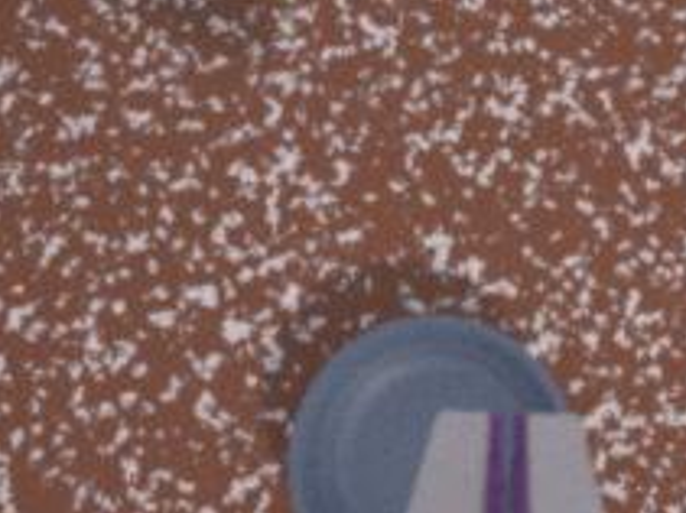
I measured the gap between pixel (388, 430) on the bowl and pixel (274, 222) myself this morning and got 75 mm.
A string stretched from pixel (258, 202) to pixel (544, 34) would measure 108 mm.
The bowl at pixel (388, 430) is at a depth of 248 mm.
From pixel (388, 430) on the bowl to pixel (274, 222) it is 75 mm.
